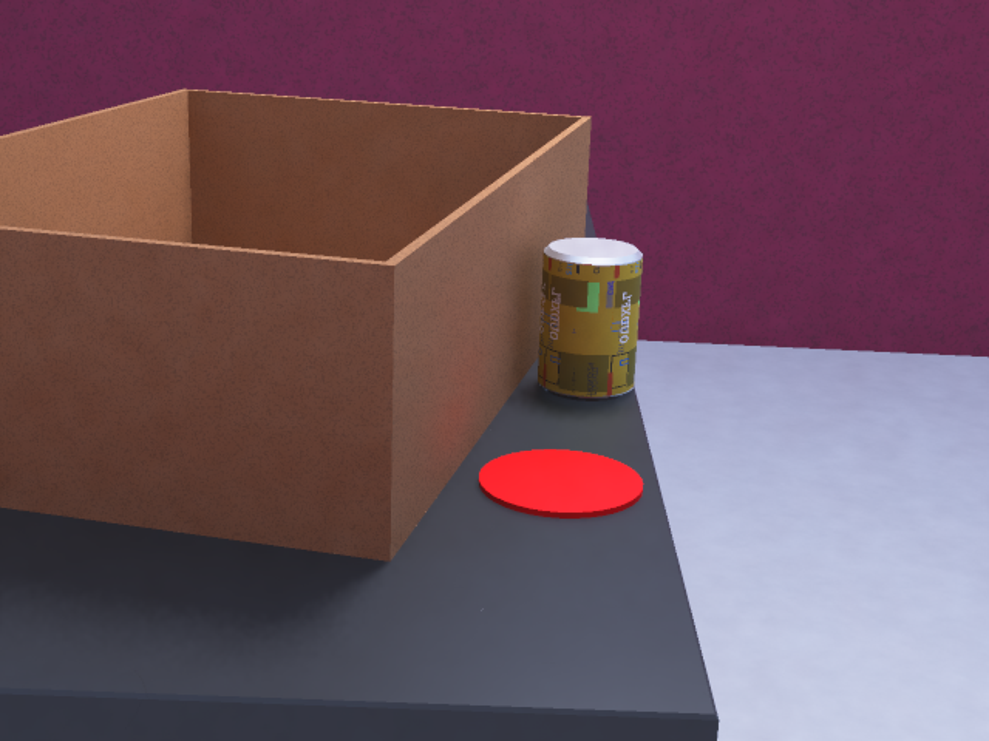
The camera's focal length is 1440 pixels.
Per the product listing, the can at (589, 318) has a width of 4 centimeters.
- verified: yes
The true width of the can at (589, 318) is 4 centimeters.
